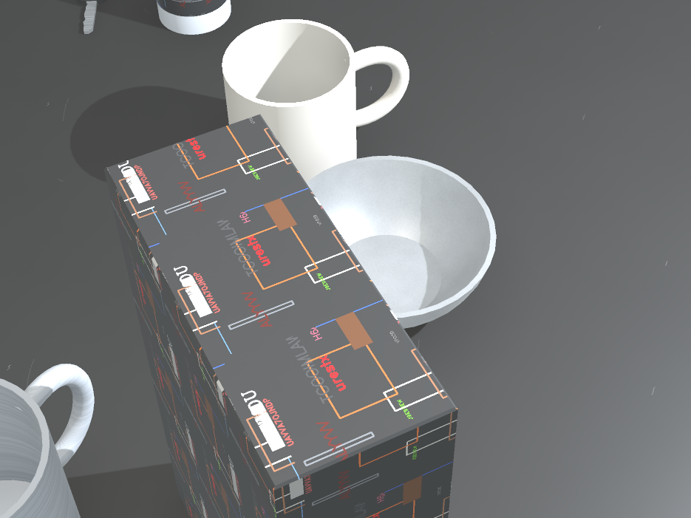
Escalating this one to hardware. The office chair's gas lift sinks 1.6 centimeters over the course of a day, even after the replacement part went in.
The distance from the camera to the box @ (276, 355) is 38.7 centimeters.
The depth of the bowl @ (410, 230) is 70.9 centimeters.
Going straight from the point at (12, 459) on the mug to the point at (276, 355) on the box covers 25.9 centimeters.
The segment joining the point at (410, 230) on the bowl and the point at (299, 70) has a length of 12.1 centimeters.
